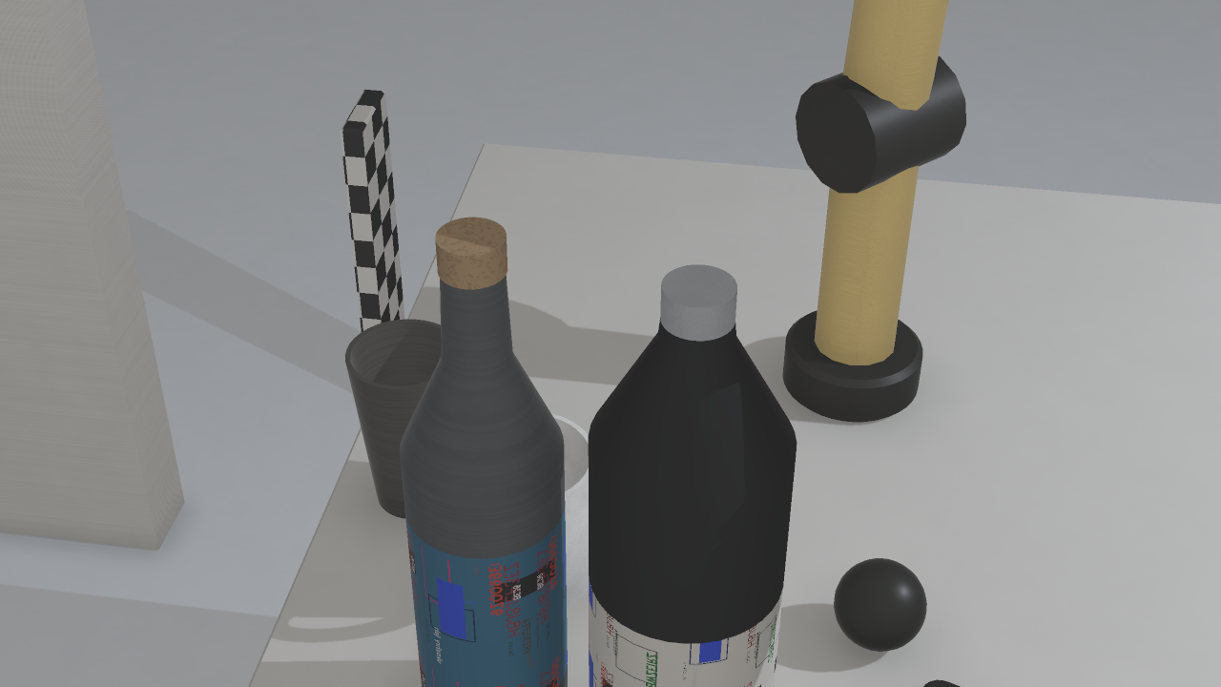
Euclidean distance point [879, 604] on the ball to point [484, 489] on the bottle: 10.2 inches.
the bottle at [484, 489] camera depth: 28.6 inches.
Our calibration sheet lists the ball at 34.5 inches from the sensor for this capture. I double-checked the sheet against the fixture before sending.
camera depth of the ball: 34.5 inches.
